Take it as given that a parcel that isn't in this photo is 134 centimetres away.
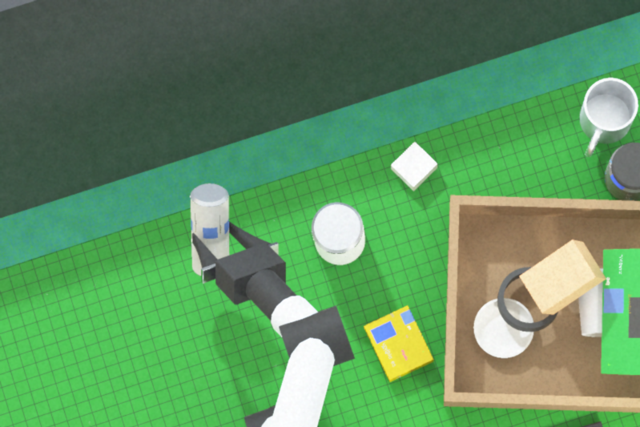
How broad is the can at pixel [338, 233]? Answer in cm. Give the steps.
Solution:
Depth ≈ 291.4 cm
Edges: (313, 237), (363, 229)
Apparent span = sqrt((363 - 313)^2 + (237 - 229)^2) = 51 px
Focal length ≈ 2040 px
Actual span = depth * apparent span / focal length = 291.4 * 51 / 2040 = 7.3 cm
